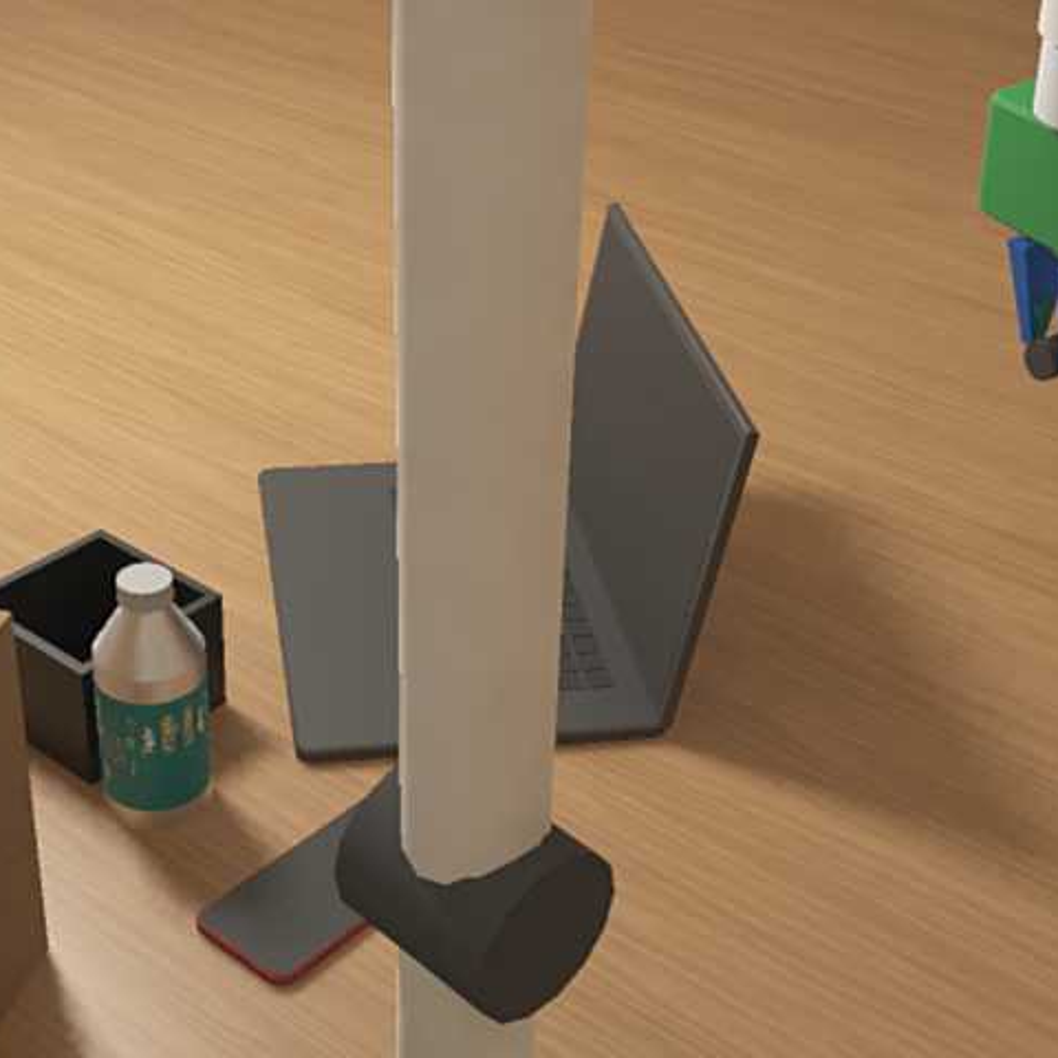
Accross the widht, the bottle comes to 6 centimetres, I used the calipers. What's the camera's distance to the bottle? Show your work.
Actual size ≈ 6.0 cm (given)
Edges: (97, 700), (205, 695)
Size in the image = √((205 − 97)² + (700 − 695)²) = 108 px
Focal length ≈ 1830 px
Depth = focal length × actual size / size in the image = 1830 × 6.0 / 108 = 101.7 cm
